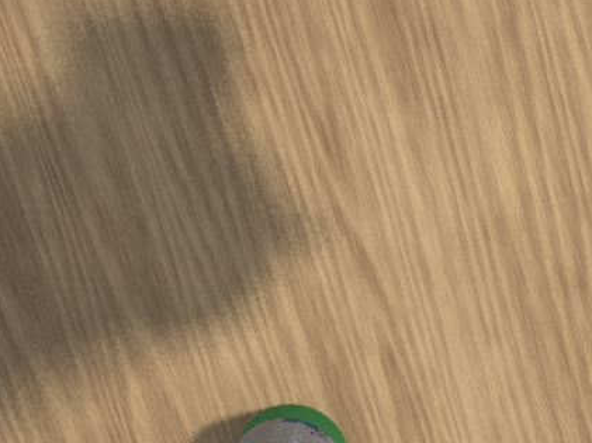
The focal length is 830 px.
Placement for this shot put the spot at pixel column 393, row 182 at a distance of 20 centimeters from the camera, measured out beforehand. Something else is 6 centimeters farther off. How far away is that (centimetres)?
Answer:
26 centimeters.
